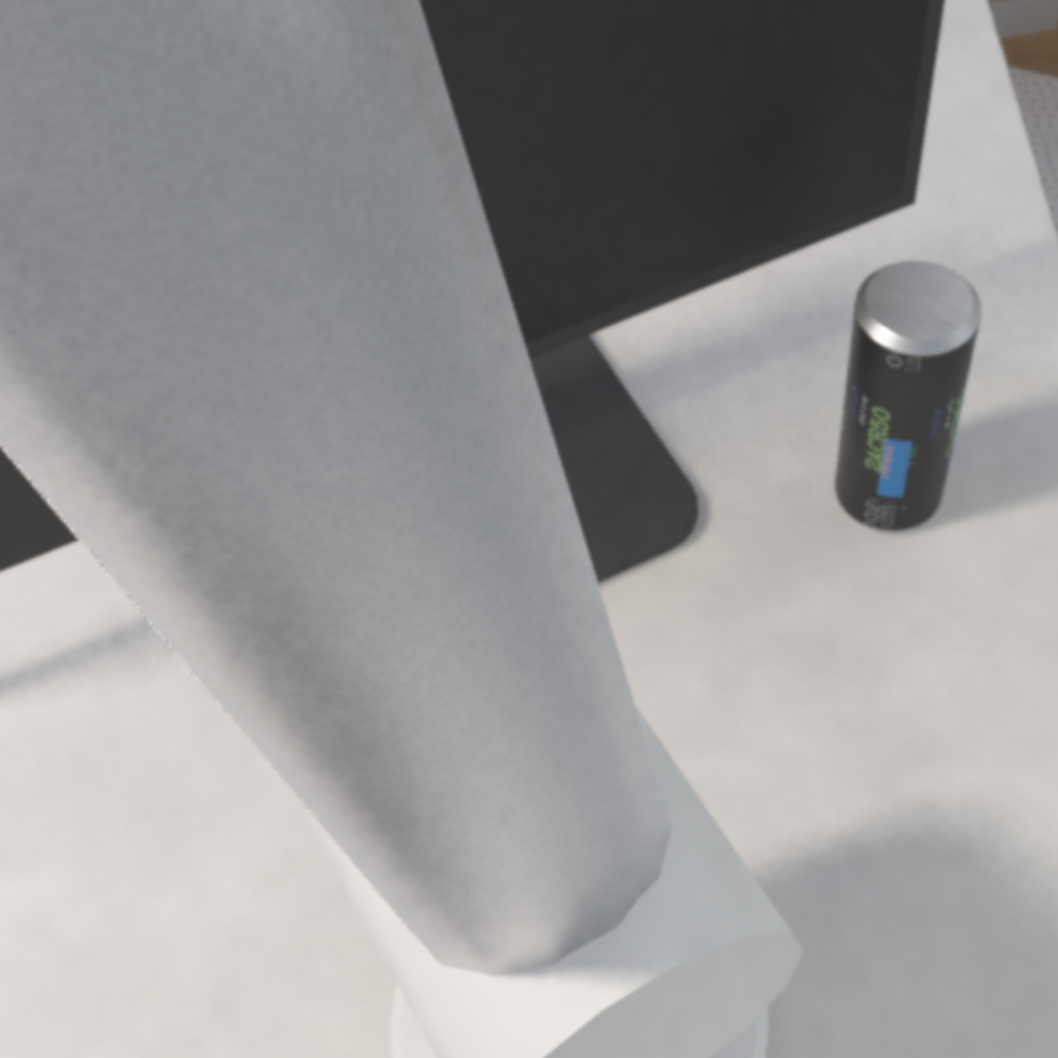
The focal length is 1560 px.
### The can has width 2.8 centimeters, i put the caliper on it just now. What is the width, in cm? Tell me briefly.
The width across the can works out to 2.8 centimeters.

